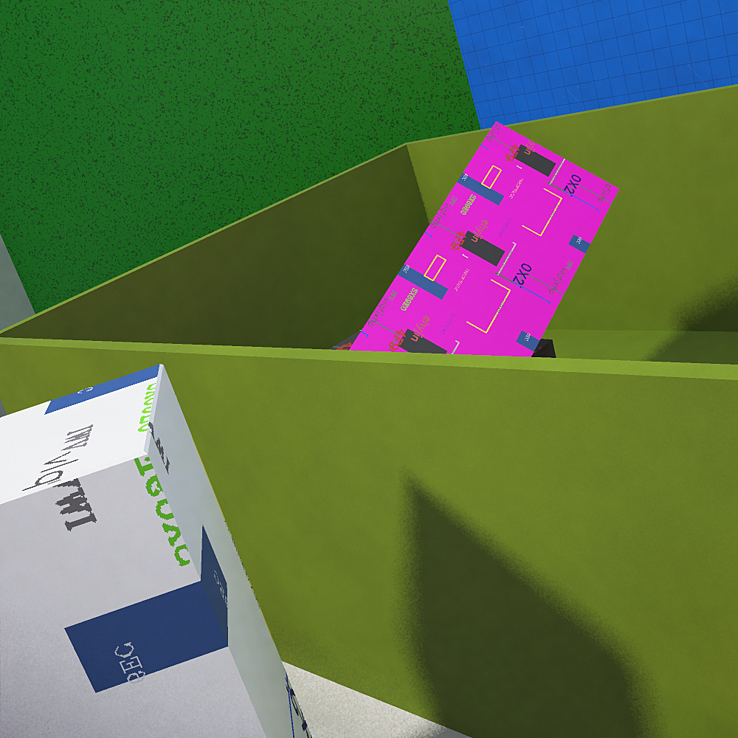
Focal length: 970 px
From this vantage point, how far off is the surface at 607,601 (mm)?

306

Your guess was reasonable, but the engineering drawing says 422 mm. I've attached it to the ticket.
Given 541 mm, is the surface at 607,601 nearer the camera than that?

Yes.

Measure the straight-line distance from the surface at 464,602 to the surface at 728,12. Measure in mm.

1130

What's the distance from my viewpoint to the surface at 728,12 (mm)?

1335

